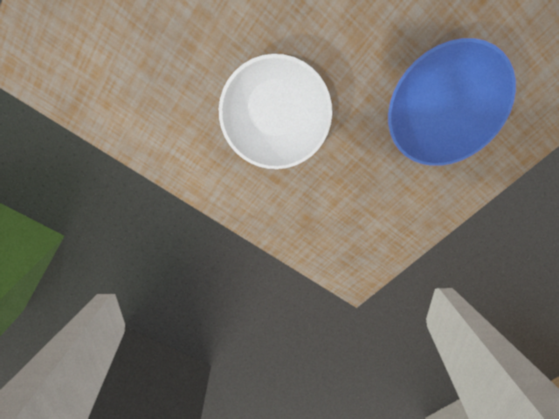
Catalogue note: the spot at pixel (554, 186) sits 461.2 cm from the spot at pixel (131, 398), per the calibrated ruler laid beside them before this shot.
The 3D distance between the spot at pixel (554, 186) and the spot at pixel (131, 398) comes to 461.2 cm.
